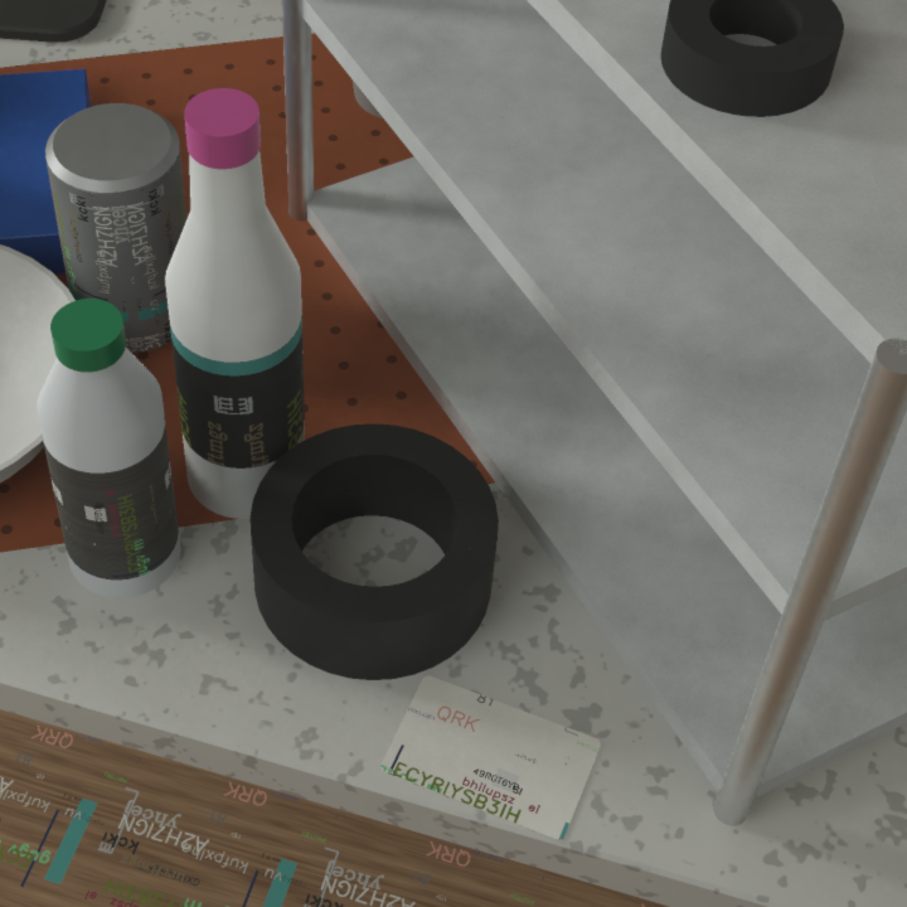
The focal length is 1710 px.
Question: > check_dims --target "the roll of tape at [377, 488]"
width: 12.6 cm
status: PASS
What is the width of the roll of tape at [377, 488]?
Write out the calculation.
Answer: True size = 12.6 cm (as stated)
Answer: 12.6 cm
